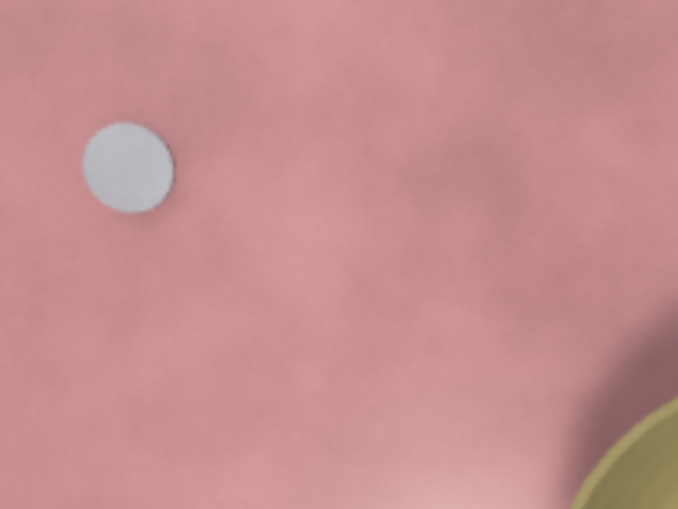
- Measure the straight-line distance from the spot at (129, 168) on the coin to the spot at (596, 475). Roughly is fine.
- Around 15 cm, point to point.
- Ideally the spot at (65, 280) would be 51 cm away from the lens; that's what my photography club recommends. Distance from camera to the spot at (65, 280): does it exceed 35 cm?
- no
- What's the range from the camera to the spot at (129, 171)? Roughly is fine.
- Looks like 25 cm.
